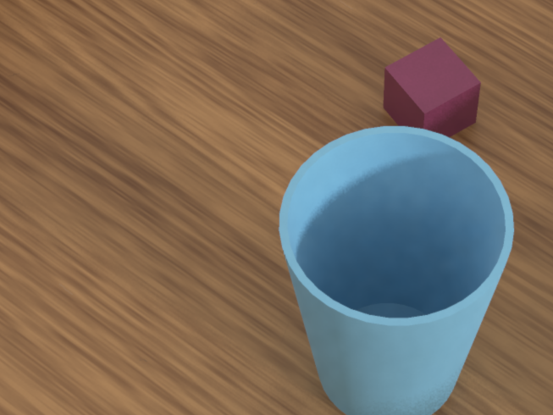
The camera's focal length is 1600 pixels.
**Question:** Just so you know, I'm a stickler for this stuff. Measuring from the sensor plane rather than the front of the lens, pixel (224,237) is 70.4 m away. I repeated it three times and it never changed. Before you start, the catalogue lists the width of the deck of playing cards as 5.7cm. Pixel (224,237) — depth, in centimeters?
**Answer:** I think there's been a mix-up: it looks like 70.4cm, not 70.4 m.

